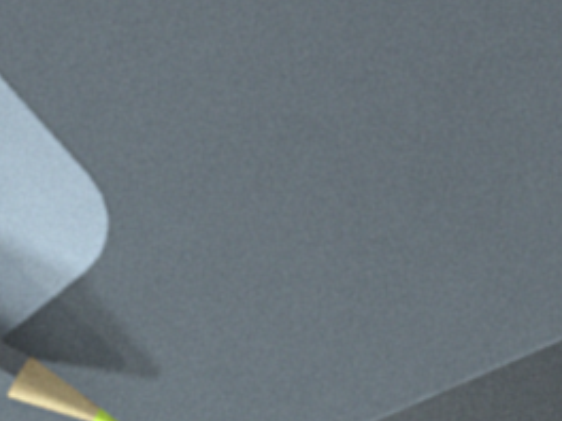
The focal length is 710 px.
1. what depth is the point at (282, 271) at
13.3 cm.
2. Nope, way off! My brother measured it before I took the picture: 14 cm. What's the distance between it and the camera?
14 cm.
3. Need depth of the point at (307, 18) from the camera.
12.7 cm.
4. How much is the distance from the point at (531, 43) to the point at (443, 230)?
3.7 cm.
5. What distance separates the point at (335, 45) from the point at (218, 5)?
2.2 cm.
